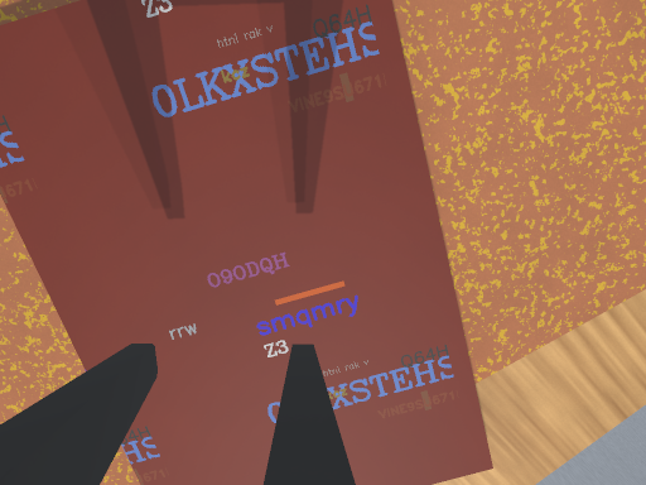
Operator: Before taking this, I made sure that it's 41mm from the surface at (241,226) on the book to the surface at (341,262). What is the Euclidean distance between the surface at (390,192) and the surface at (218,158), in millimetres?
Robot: 65mm.
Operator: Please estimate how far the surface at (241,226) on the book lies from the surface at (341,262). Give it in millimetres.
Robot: 41mm.
